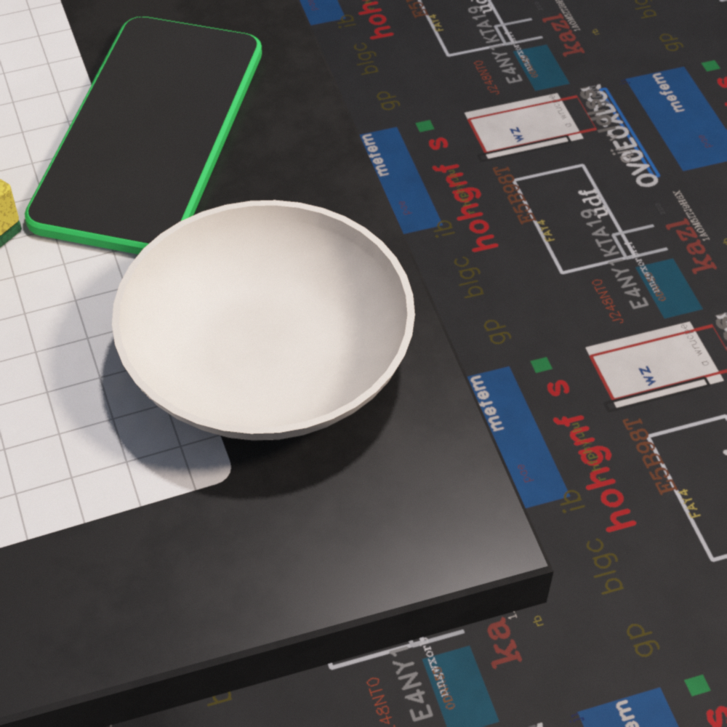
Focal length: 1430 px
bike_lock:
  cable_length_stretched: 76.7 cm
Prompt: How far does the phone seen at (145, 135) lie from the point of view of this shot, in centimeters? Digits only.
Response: 69.9

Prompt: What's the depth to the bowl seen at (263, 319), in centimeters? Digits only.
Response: 63.5

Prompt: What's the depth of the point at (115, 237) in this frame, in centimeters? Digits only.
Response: 65.9

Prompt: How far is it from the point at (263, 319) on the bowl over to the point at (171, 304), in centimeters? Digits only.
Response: 4.1

